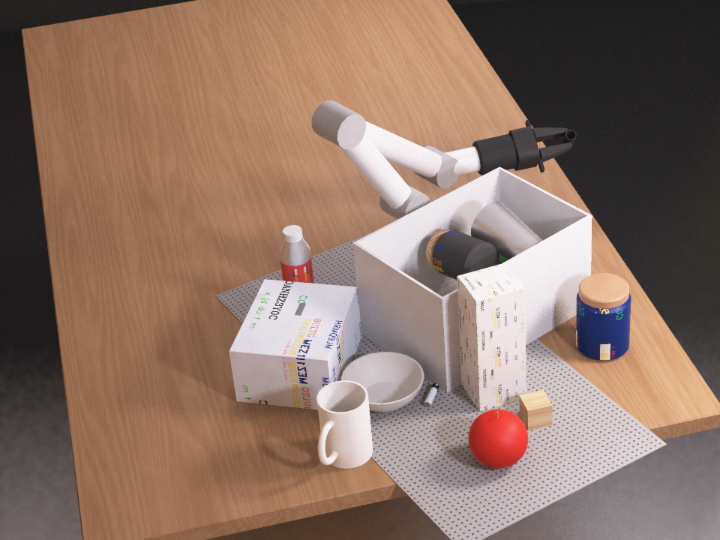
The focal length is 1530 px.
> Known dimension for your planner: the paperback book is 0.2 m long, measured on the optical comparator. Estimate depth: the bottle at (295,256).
2.4 m
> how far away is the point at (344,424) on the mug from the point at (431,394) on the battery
0.19 m
